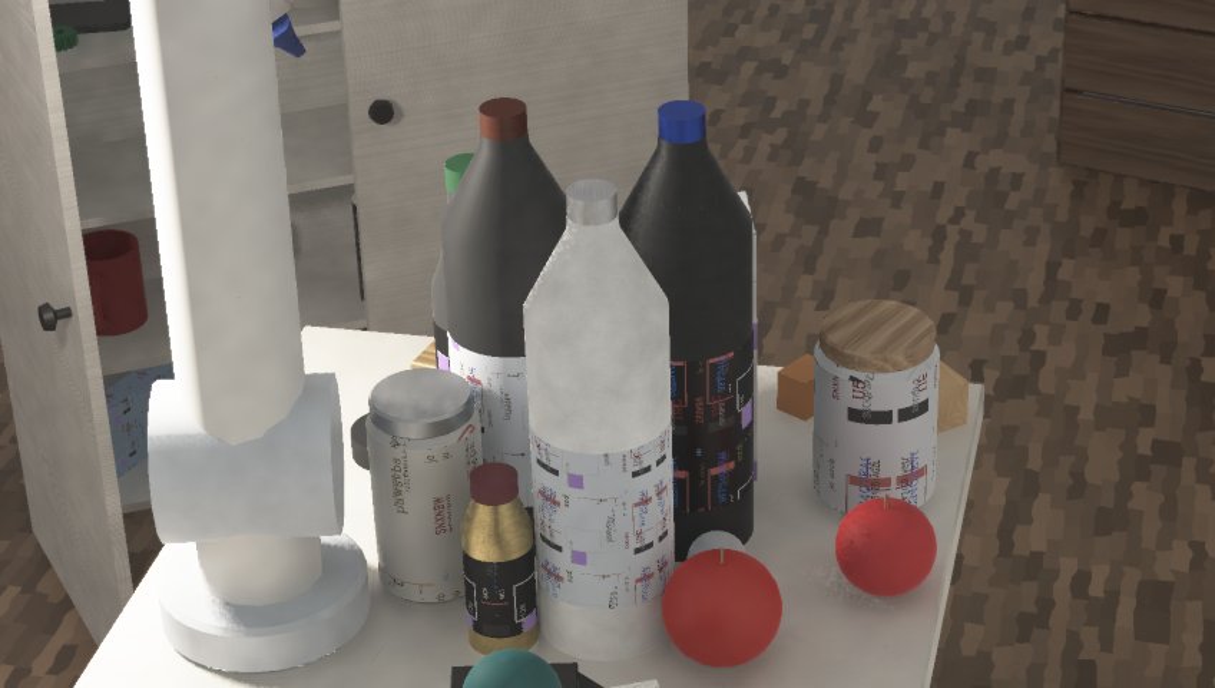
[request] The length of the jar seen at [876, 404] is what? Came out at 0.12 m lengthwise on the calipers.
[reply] 0.12 m
